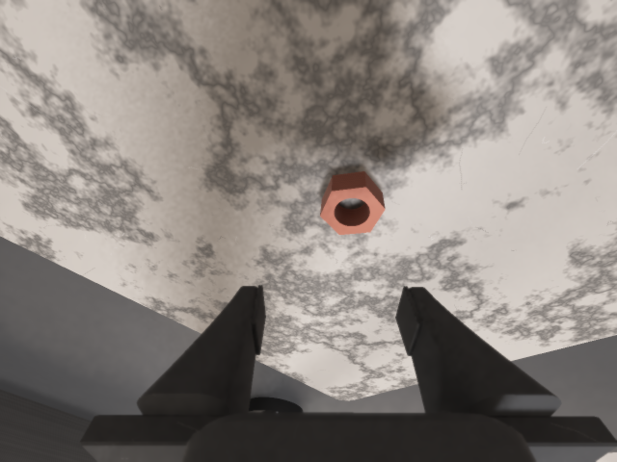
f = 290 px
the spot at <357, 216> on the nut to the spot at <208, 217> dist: 10.1 centimeters
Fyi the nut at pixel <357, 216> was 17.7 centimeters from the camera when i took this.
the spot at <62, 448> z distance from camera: 56.2 centimeters
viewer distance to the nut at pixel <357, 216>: 17.7 centimeters
